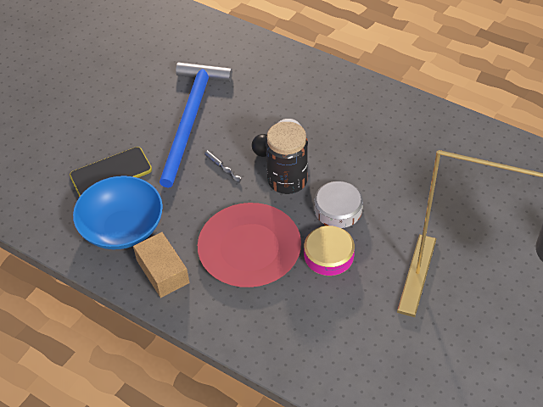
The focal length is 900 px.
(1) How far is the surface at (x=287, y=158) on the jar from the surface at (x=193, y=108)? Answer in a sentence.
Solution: Between the surface at (x=287, y=158) on the jar and the surface at (x=193, y=108), the distance is 28cm.
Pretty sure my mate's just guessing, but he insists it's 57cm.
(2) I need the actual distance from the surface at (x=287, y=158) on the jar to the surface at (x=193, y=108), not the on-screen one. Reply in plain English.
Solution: Straight-line distance, the surface at (x=287, y=158) on the jar to the surface at (x=193, y=108): 28cm.
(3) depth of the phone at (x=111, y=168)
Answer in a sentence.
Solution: The phone at (x=111, y=168) has a depth from the camera of 167cm.
